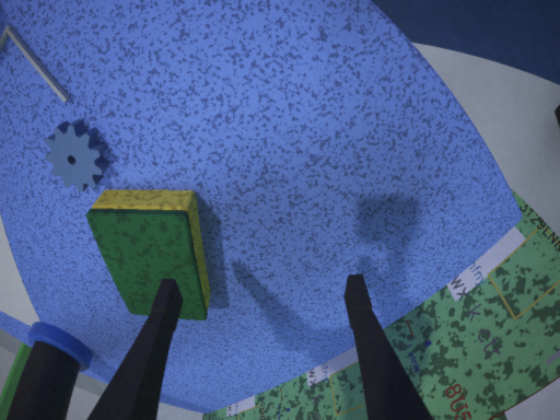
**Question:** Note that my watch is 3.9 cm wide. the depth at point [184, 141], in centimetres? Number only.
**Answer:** 13.3

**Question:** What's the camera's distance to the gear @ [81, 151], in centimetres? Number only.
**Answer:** 12

